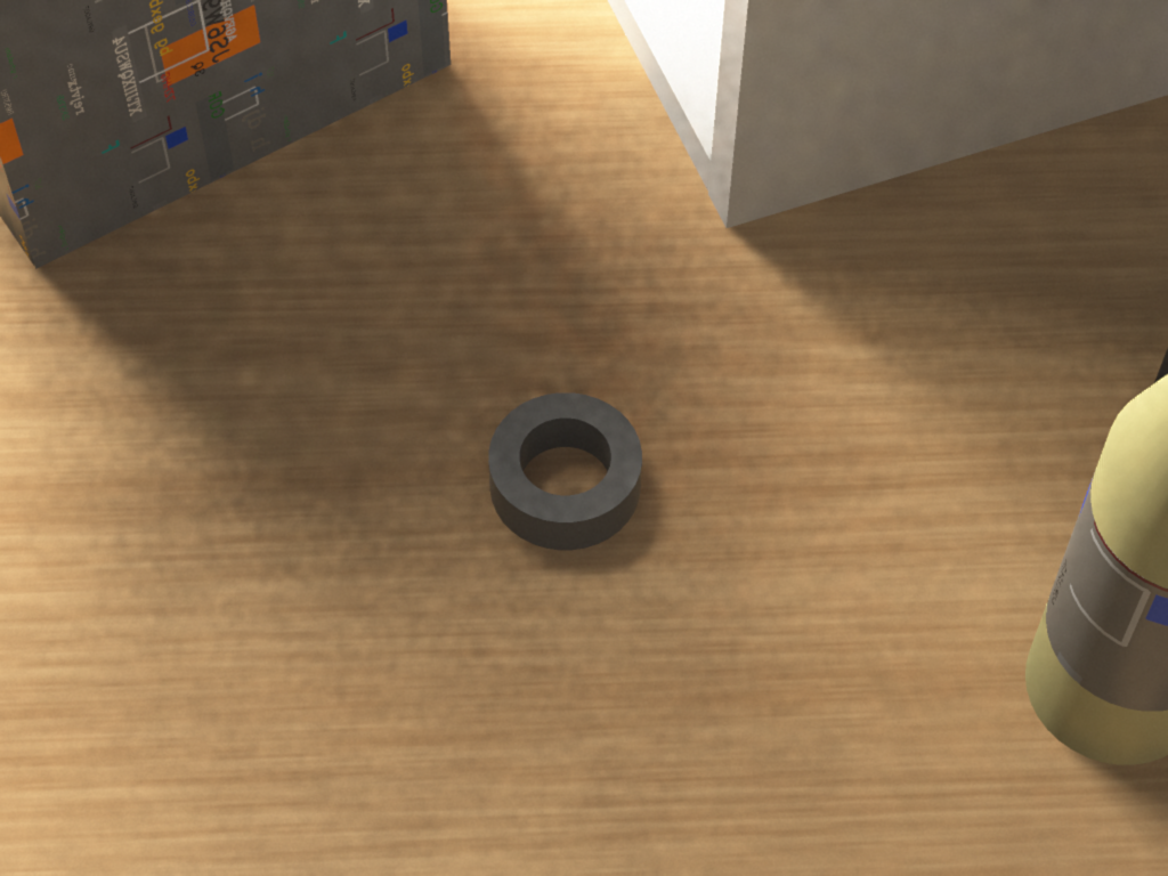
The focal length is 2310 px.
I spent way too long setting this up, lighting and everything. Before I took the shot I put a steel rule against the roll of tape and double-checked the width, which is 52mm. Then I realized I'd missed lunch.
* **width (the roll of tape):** 52mm
